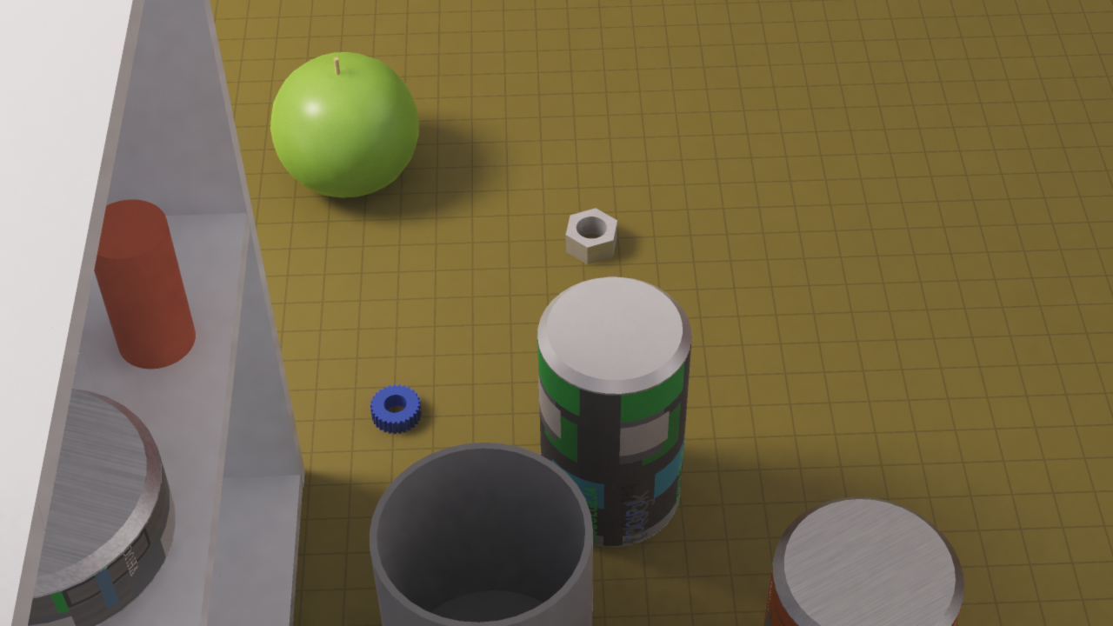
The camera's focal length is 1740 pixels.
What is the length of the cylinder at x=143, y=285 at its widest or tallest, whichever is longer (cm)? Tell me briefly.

Around 6.5cm long.

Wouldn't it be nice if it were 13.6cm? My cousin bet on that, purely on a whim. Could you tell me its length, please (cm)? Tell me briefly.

Roughly 6.5cm.

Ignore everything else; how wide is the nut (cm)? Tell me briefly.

Somewhere near 2.6cm.

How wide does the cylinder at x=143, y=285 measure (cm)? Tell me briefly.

Approximately 2.8cm.

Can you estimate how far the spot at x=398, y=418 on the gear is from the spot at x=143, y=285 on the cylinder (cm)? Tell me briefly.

Roughly 26cm.

